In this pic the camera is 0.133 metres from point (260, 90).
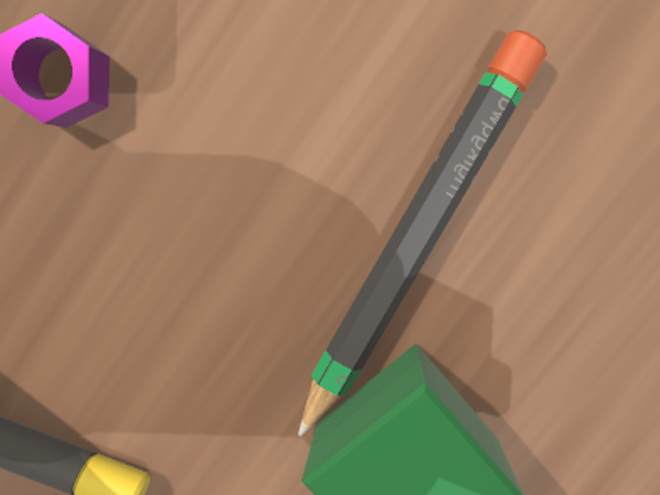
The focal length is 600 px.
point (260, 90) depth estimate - 0.133 metres
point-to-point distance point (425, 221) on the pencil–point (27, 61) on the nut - 0.088 metres
